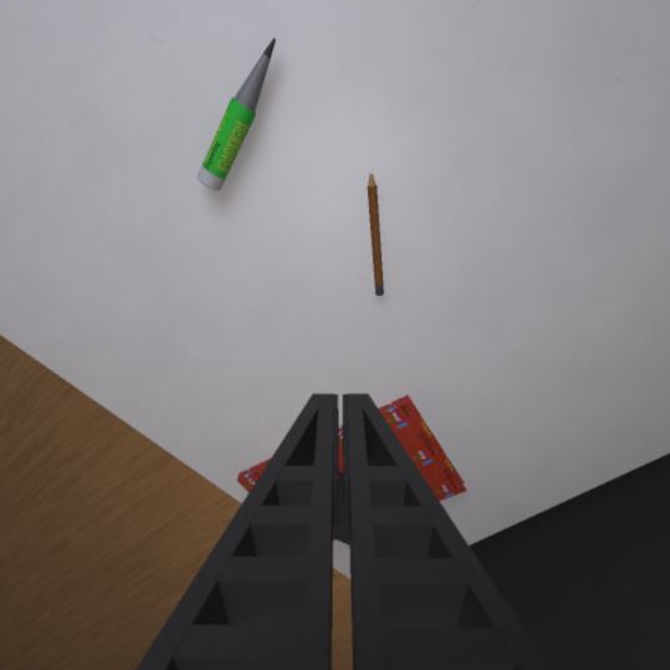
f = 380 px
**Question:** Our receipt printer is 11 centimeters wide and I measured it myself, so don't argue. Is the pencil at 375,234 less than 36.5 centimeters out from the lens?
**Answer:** yes

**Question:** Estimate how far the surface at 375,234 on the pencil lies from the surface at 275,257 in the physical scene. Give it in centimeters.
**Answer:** 8.9 centimeters

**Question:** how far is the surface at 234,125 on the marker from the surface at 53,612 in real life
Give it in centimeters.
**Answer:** 244.9 centimeters

